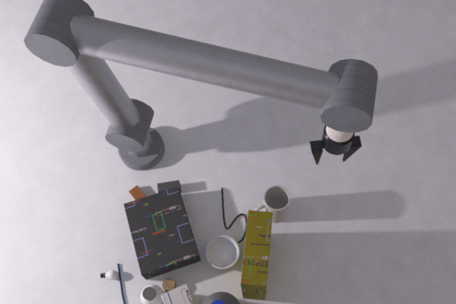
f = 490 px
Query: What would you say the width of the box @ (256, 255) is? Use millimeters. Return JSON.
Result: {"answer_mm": 55}
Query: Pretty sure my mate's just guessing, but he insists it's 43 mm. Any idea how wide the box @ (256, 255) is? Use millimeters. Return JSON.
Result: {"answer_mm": 55}
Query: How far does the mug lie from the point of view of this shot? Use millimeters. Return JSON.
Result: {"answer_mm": 1345}
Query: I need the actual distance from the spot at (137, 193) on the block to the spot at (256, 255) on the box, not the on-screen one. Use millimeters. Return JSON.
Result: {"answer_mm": 433}
